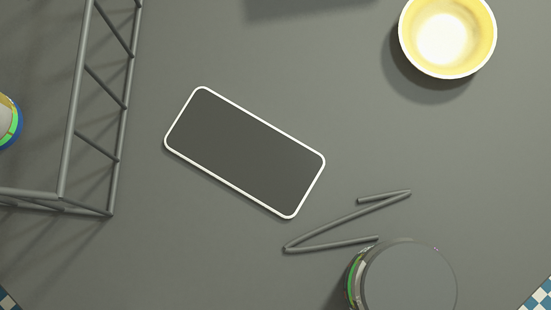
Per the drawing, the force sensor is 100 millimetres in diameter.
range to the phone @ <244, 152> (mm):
713
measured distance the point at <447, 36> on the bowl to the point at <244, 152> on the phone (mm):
231
